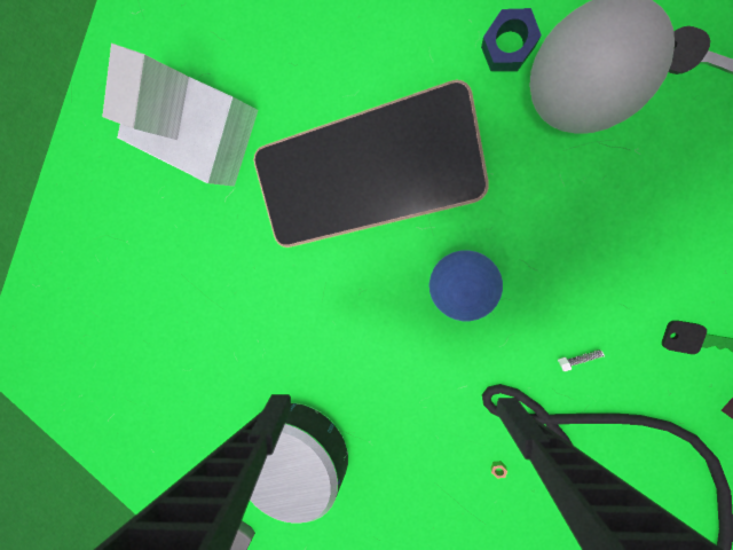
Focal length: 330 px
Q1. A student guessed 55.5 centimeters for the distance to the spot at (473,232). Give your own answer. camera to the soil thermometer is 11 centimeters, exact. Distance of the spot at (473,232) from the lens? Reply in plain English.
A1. The spot at (473,232) sits 21.6 centimeters from the camera.

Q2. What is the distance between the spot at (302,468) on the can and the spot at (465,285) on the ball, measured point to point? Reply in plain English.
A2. The 3D distance between the spot at (302,468) on the can and the spot at (465,285) on the ball comes to 17.7 centimeters.

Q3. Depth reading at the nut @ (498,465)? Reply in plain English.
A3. The depth of the nut @ (498,465) is 23.6 centimeters.

